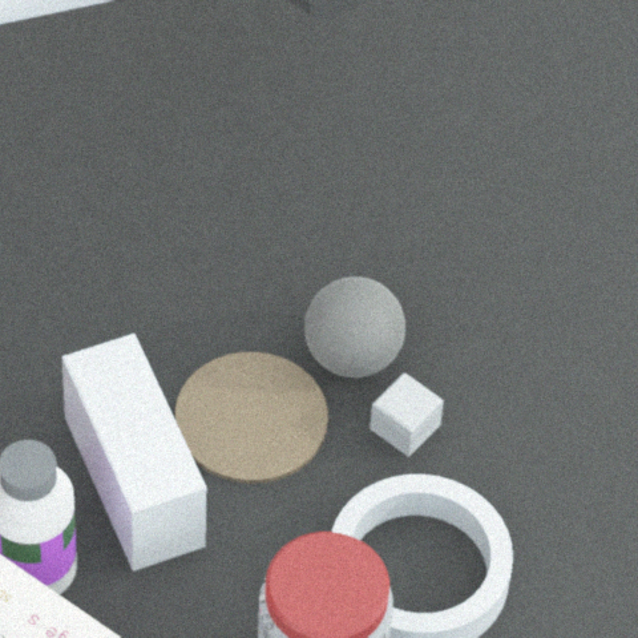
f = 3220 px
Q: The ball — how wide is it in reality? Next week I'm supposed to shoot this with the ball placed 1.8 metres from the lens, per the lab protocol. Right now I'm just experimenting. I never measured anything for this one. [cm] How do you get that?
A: Distance: about 179.7 cm
Opposite edges: (305, 326), (404, 326)
Size in the image = 404 - 305 = 99 px
Physical size = distance * size in the image / focal length = 179.7 * 99 / 3220 = 5.5 cm
